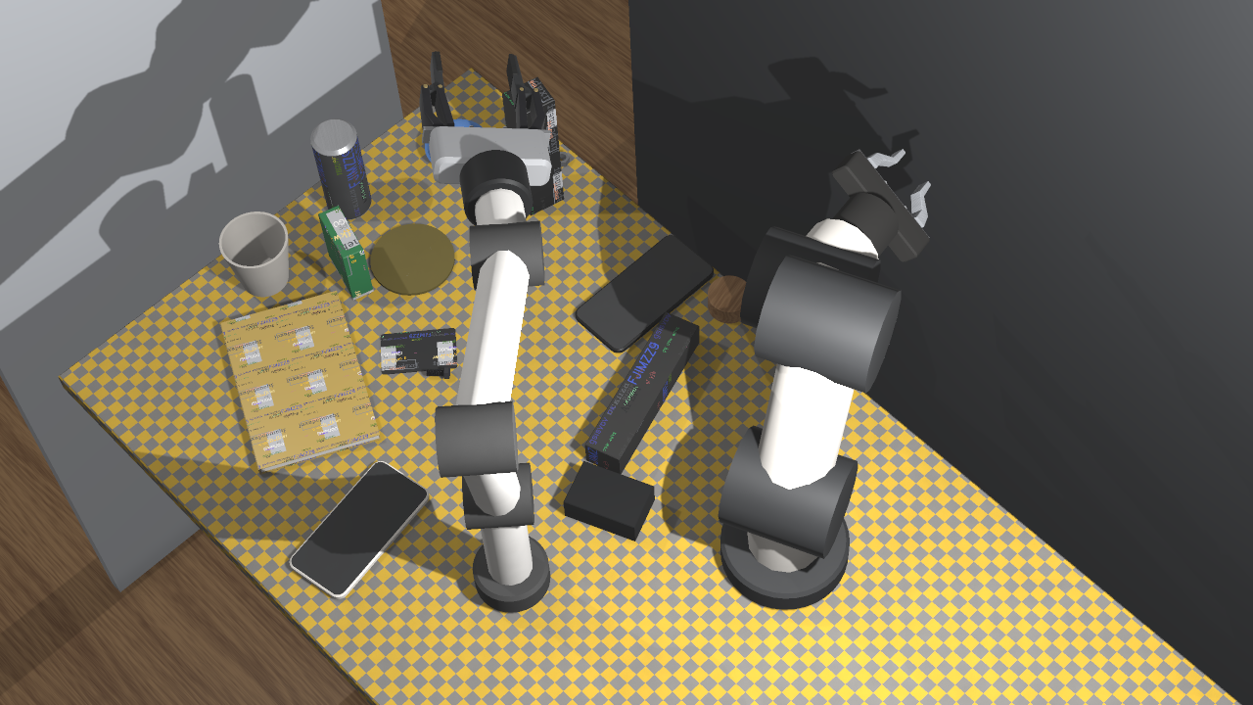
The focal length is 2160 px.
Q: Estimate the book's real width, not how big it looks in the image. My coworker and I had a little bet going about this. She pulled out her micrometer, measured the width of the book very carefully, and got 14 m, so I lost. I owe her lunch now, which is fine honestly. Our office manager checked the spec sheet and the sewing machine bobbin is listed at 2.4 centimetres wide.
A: That 14 m doesn't fit this picture. I'd estimate 14 centimetres.
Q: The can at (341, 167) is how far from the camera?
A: 247 centimetres.
